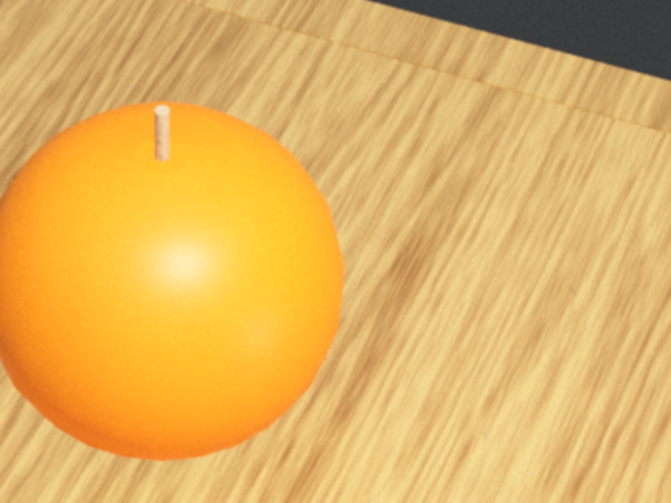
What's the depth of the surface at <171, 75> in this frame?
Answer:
535 millimetres
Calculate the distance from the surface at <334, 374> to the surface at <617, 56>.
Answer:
1970 millimetres
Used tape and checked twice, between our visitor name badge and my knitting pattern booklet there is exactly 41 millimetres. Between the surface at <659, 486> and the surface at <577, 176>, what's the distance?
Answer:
82 millimetres
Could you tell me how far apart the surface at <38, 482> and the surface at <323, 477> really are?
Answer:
51 millimetres
